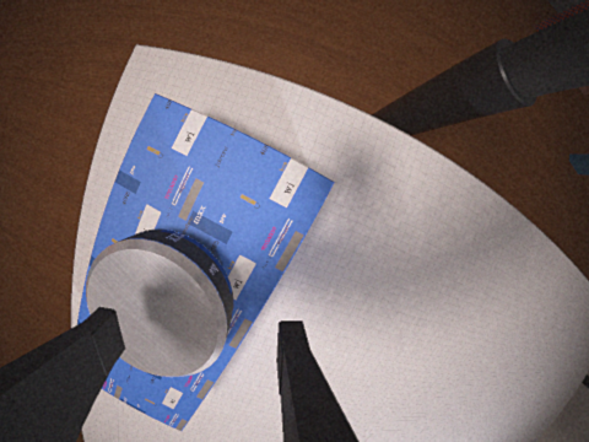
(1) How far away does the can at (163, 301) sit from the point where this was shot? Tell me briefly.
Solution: It's 11 cm away.
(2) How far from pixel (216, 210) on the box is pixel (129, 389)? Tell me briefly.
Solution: I get 17.5 cm.
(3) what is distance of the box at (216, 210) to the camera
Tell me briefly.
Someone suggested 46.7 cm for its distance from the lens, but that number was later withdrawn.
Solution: Estimated at 14 cm.
